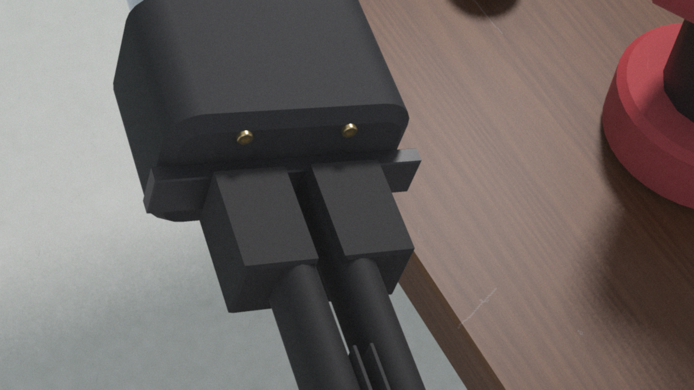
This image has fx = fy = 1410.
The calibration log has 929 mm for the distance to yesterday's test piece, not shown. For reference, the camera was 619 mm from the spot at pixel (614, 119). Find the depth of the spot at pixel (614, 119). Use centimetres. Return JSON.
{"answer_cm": 61.9}

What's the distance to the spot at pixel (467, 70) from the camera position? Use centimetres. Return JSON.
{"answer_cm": 65.2}

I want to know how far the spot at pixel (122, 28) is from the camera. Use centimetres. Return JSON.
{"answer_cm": 183.6}

